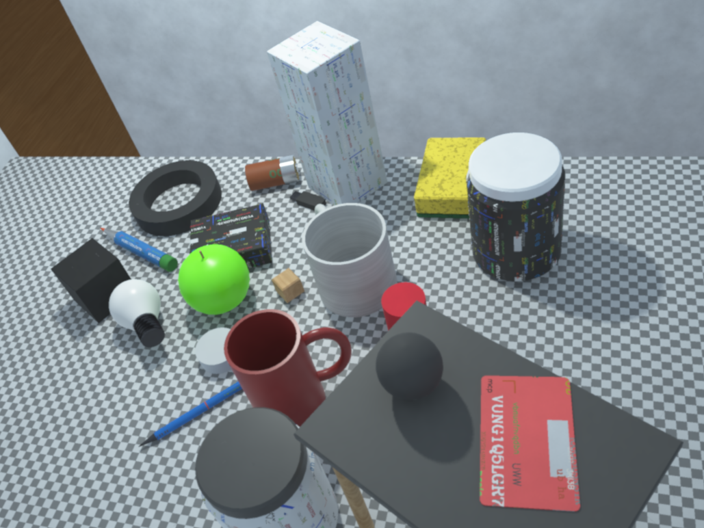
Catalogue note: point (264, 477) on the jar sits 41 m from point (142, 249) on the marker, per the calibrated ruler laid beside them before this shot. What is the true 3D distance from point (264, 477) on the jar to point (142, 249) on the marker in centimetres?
It looks closer to 41 cm, so I'd double-check that 41 m.

